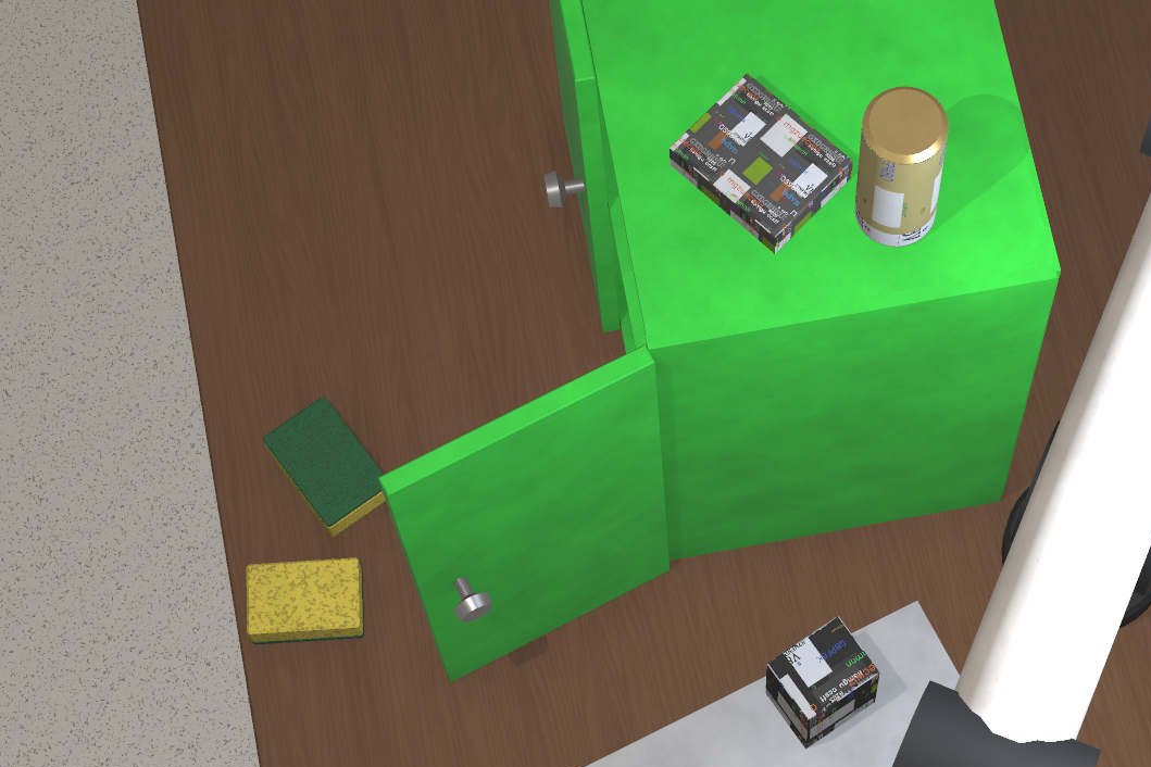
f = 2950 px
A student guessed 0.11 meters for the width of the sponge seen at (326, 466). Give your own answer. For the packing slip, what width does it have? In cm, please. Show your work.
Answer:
Depth ~ 232.1 cm
Edges: (296, 489), (359, 442)
Size in pixels = sqrt((359 - 296)**2 + (489 - 442)**2) = 79 px
Physical size = depth * size in pixels / focal length = 232.1 * 79 / 2950 = 6.2 cm
